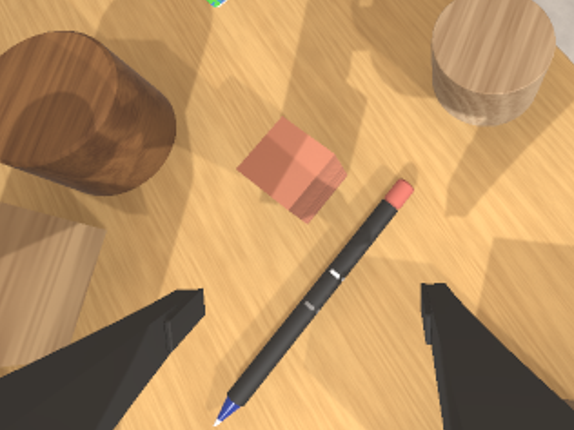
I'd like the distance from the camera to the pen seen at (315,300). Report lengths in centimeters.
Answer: 19.3
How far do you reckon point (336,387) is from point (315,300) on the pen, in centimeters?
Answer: 3.6
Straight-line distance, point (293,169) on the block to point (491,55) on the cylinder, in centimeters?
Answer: 9.3
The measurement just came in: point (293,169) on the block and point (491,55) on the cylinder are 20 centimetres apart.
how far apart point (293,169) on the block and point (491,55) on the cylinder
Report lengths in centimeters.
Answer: 20
